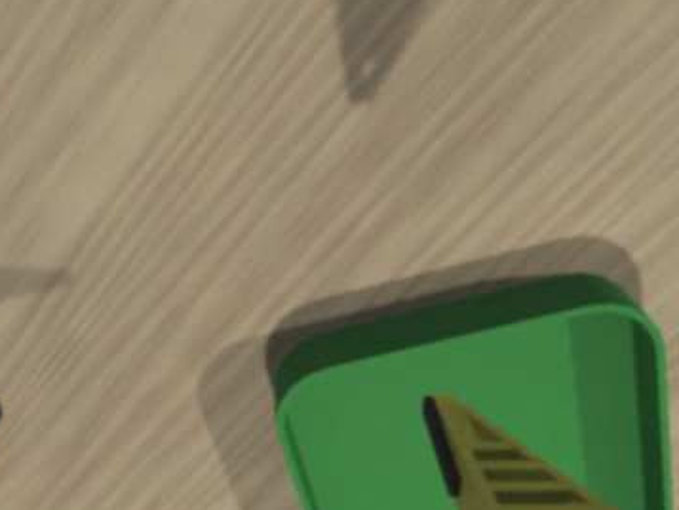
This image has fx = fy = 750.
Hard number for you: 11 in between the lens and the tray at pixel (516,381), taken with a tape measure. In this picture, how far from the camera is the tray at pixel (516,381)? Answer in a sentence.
The answer is 11 in.
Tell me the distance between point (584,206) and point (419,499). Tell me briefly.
5.1 in
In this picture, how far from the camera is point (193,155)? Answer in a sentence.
It's 9.2 in away.
